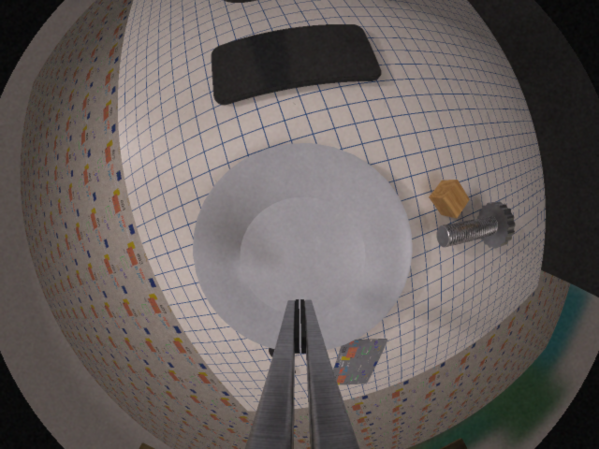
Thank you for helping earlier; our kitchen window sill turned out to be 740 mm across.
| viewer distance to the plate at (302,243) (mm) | 166 |
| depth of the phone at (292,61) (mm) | 136 |
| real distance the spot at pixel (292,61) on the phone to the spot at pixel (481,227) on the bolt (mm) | 226 |
